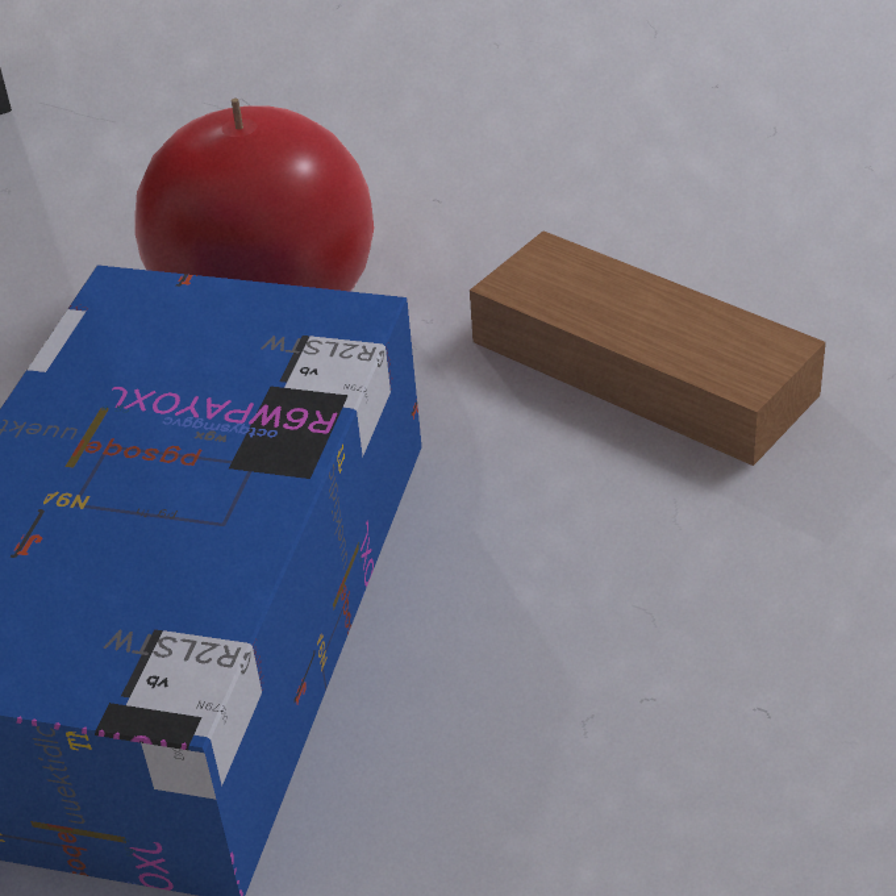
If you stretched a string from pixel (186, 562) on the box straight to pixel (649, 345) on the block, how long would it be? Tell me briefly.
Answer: The distance from pixel (186, 562) on the box to pixel (649, 345) on the block is 185 millimetres.
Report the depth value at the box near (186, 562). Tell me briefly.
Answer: Measured from the camera, the box near (186, 562) is 442 millimetres away.
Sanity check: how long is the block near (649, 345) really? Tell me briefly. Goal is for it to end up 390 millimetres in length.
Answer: Along its longest axis, the block near (649, 345) measures 117 millimetres.
